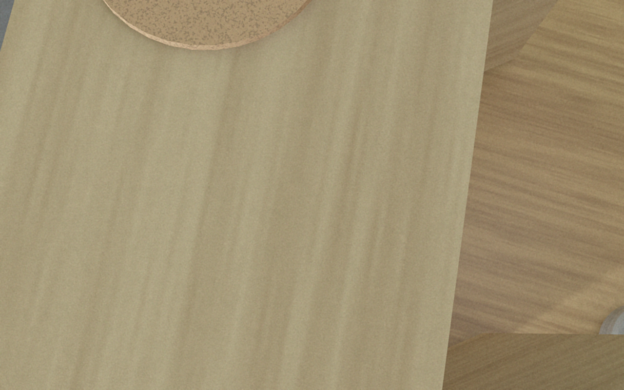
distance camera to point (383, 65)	23.5 cm
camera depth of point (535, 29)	62.8 cm
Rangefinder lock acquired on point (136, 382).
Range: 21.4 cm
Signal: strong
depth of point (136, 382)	21.4 cm
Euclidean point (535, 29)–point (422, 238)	46.8 cm
